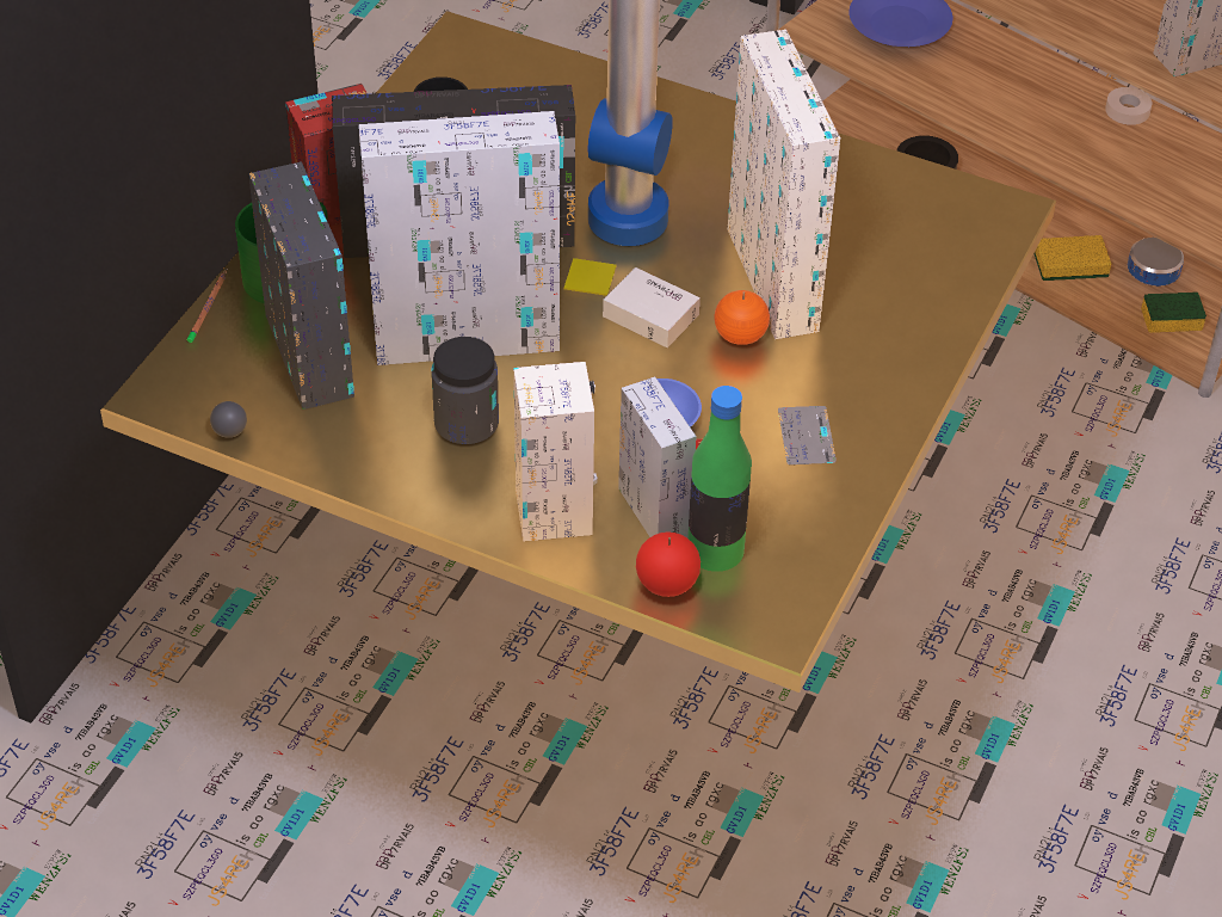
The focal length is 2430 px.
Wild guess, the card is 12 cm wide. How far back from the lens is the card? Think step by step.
Actual span ≈ 5.3 cm
Edges: (782, 439), (830, 431)
Span in the image = √((830 - 782)² + (439 - 431)²) = 49 px
Distance = focal length · actual span / span in the image = 2430 · 5.3 / 49 = 262.8 cm
